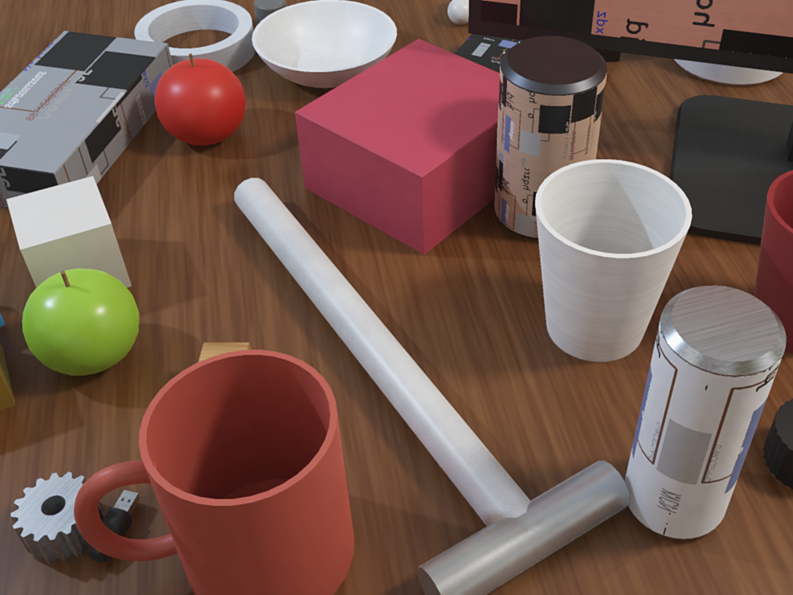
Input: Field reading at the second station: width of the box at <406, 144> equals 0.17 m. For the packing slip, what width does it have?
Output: 0.17 m
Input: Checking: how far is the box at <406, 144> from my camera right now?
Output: roughly 0.797 m
